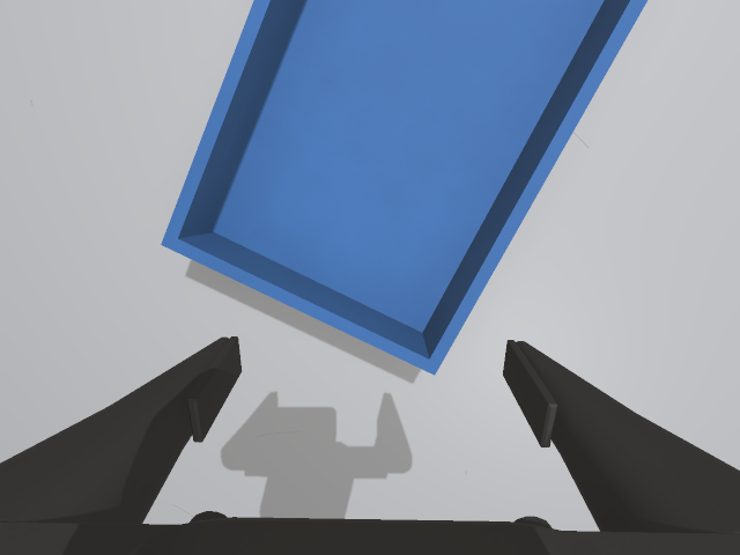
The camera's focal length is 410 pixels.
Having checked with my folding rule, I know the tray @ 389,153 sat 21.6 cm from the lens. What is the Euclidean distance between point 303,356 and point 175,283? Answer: About 8.5 cm
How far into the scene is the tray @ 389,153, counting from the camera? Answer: 21.6 cm
